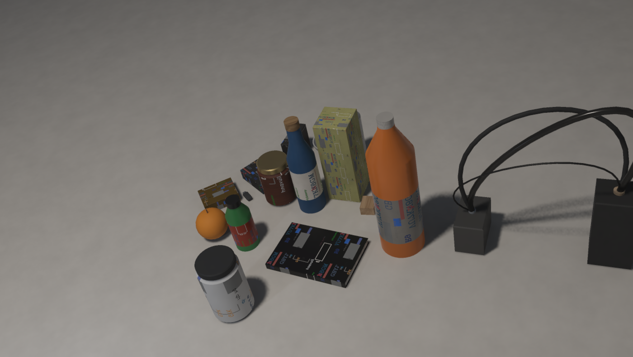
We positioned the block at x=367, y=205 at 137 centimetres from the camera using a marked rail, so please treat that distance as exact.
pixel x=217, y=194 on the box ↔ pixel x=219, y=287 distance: 37 centimetres
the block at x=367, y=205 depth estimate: 137 centimetres
